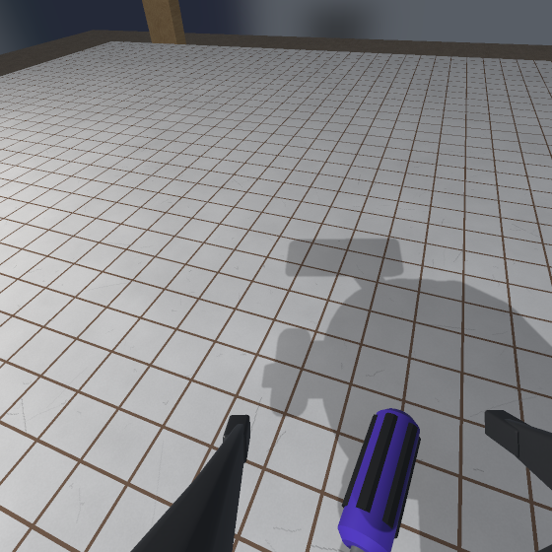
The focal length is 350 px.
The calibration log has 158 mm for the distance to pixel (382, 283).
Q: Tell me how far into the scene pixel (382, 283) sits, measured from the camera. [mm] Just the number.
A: 158
